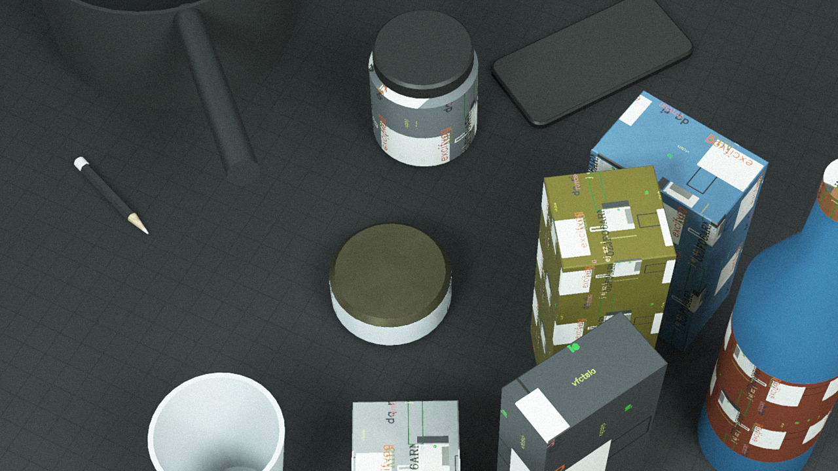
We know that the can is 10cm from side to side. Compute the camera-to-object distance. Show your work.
Real size ≈ 10.0 cm (from the question)
Edges: (330, 283), (451, 283)
Size in pixels = 451 - 330 = 121 px
Focal length ≈ 1540 px
Depth = focal length · real size / size in pixels = 1540 · 10.0 / 121 = 127.3 cm
